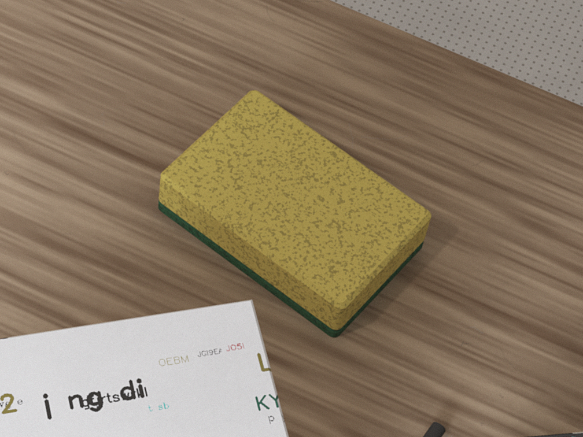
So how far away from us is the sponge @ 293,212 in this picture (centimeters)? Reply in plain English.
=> Relative to the camera, the sponge @ 293,212 sits at a depth of 85 cm.
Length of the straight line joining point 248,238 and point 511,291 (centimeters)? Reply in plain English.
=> Taking depth into account, point 248,238 and point 511,291 are 12.9 cm apart.
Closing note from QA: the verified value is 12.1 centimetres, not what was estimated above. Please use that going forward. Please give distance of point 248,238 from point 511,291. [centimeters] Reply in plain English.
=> The 3D distance between point 248,238 and point 511,291 comes to 12.1 cm.
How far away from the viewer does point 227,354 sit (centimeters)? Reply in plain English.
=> Point 227,354 has a depth from the camera of 55.1 cm.
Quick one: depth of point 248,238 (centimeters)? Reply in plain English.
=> The z-distance from the camera to point 248,238 is 79 cm.
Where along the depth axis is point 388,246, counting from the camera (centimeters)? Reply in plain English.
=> The scene depth at point 388,246 is 79.4 cm.
